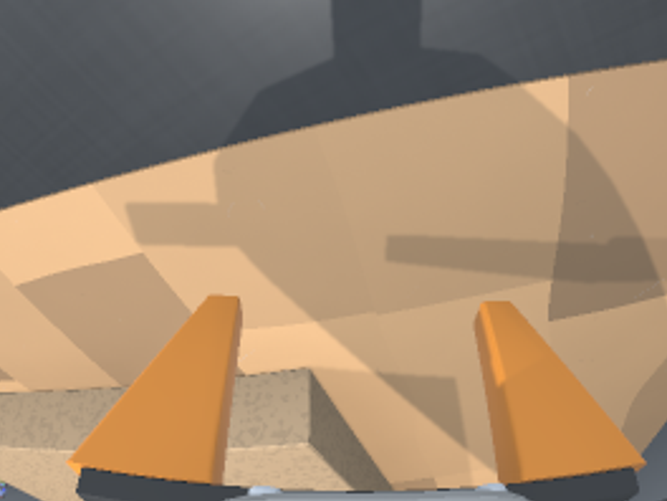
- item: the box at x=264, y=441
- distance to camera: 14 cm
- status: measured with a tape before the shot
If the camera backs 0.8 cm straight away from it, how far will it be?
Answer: 14.8 cm
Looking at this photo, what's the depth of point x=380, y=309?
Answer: 13.1 cm
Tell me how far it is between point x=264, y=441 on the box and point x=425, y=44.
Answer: 11.1 cm
